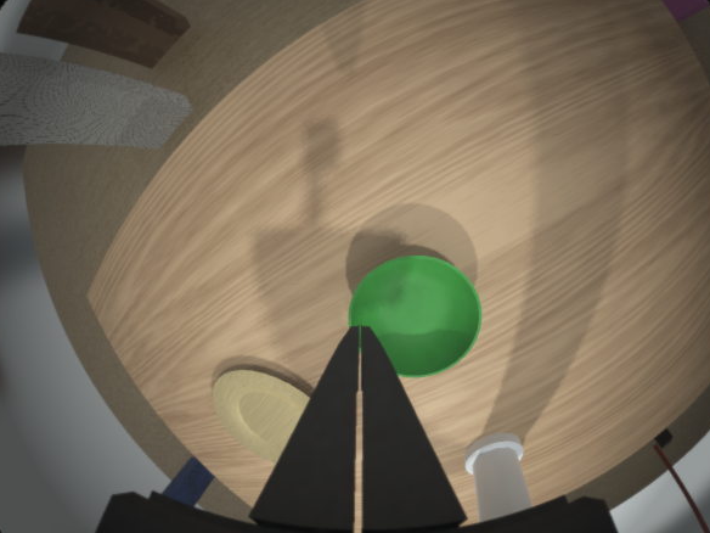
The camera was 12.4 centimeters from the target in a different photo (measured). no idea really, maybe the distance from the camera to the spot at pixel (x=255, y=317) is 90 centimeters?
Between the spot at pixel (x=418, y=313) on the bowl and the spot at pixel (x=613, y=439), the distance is 48.6 centimeters.
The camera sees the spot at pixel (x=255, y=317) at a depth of 32.2 centimeters.
